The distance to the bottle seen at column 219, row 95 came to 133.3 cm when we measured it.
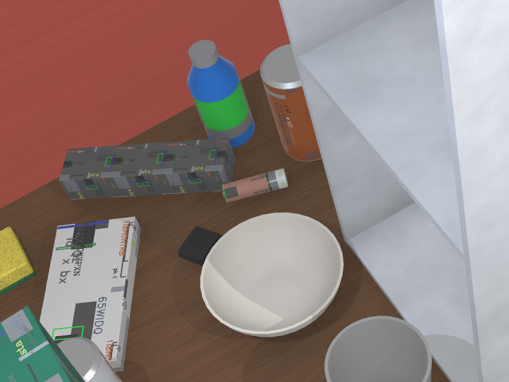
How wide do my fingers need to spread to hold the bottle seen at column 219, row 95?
6.6 cm
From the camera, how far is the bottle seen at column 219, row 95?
133.3 cm
